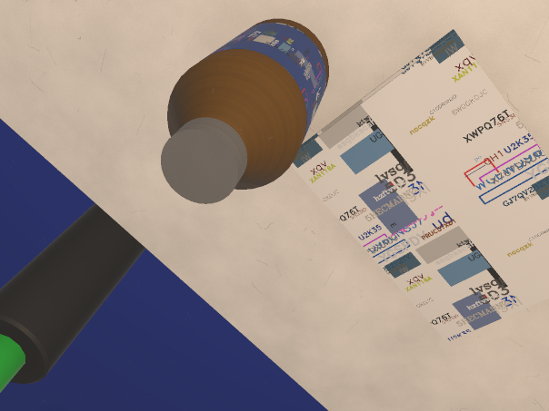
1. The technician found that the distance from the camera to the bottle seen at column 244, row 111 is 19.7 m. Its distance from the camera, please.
It looks closer to 19.7 cm, so I'd double-check that 19.7 m.
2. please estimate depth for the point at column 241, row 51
21.7 cm.
